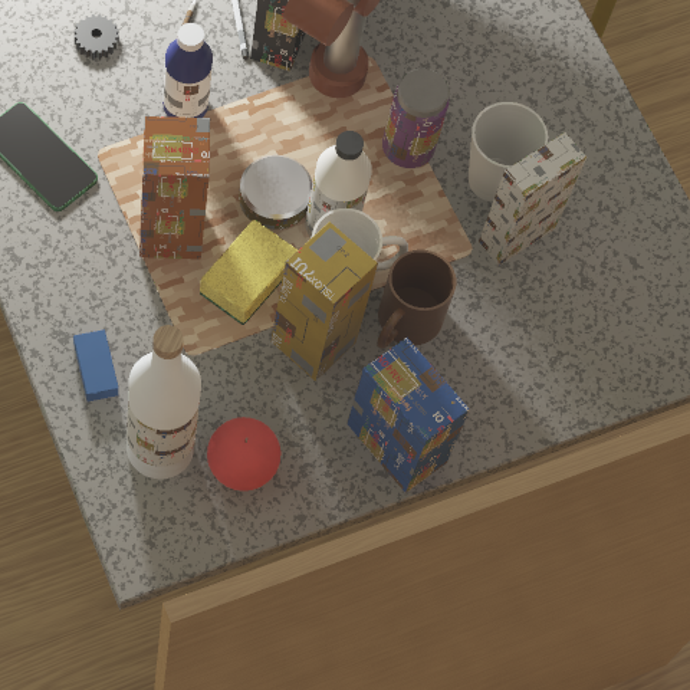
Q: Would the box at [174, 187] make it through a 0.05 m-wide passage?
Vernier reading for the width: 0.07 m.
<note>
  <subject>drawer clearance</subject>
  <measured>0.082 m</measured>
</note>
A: no
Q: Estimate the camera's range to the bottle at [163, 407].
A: 2.15 m
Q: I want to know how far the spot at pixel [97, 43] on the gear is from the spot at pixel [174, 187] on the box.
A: 0.34 m
